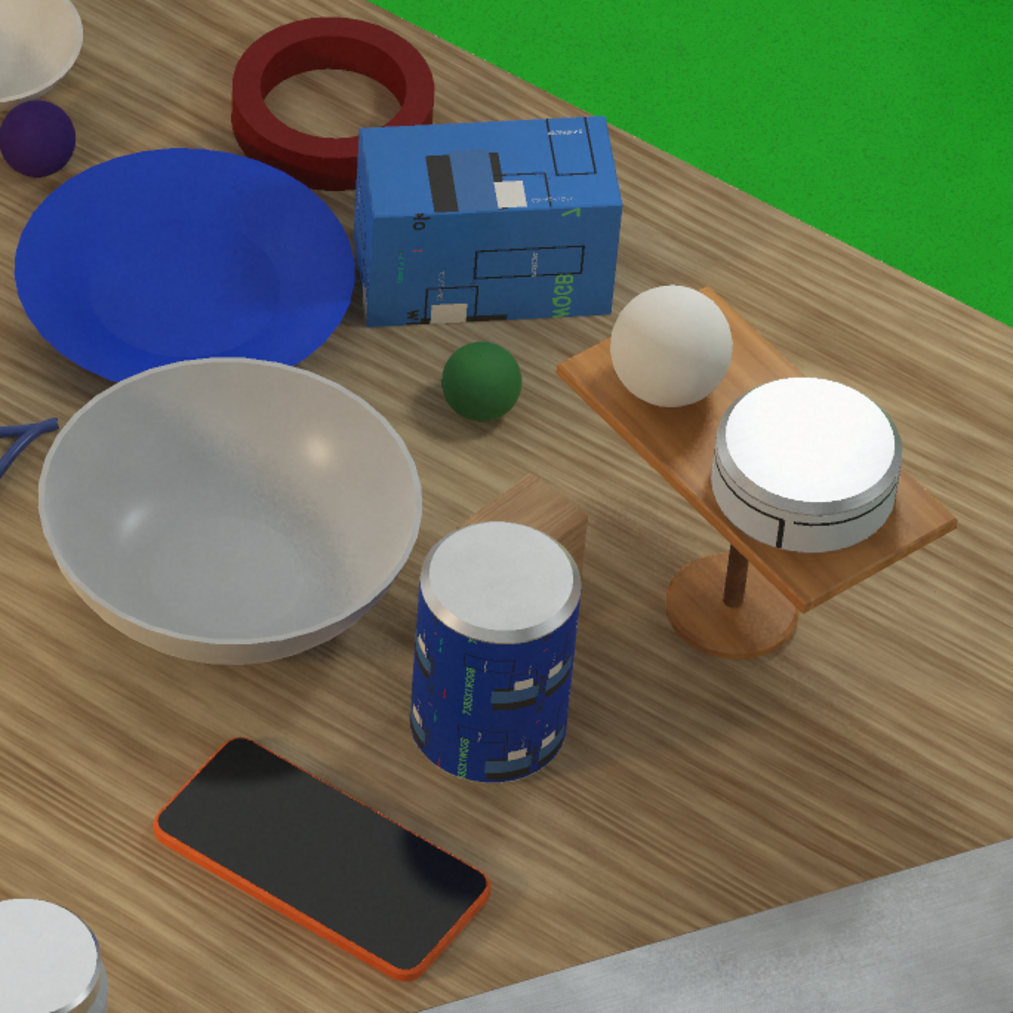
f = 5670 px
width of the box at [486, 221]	0.13 metres.
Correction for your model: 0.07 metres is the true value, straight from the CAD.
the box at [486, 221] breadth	0.07 metres.
